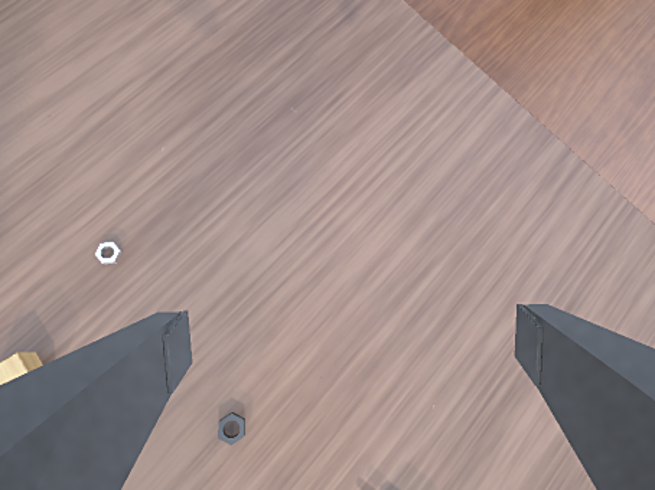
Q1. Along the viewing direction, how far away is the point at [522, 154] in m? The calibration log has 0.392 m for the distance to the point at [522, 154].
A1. 0.392

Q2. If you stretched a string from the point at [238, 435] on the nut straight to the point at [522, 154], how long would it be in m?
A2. 0.296

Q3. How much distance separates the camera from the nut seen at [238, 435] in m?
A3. 0.319

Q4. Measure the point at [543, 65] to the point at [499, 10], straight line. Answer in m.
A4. 0.195

